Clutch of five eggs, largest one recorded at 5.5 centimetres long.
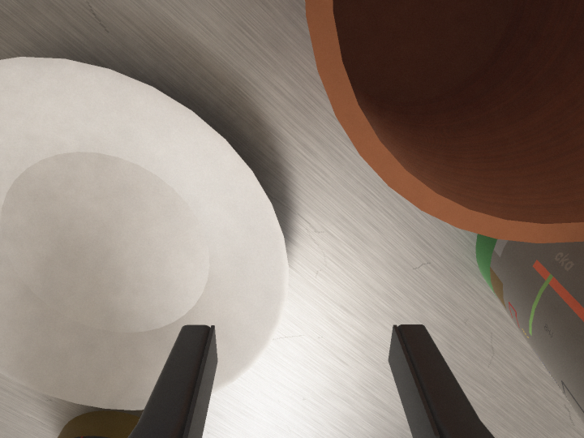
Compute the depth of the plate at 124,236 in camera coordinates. about 16.6 centimetres
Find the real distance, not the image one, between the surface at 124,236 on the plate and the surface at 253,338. about 6.8 centimetres
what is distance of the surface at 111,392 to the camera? about 18.9 centimetres
